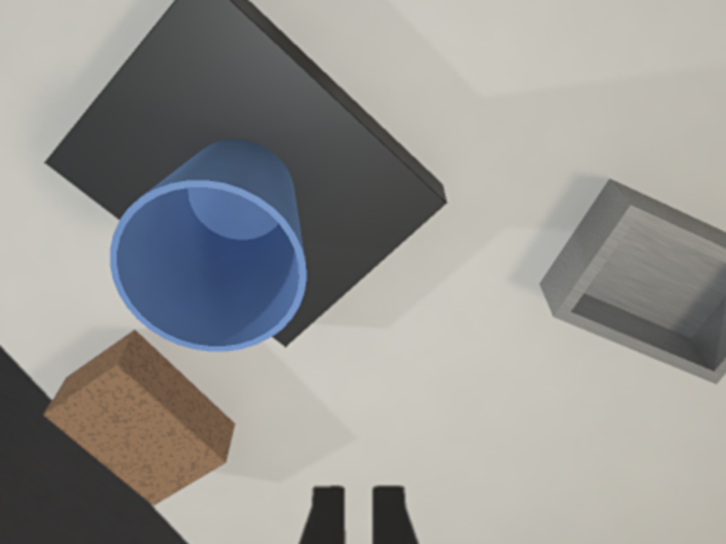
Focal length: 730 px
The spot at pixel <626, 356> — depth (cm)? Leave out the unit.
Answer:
48
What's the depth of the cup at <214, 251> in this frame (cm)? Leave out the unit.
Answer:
38.9
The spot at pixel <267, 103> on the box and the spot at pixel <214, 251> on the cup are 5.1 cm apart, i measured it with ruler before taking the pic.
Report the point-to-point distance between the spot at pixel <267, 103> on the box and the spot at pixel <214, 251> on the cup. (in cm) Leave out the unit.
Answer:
5.1
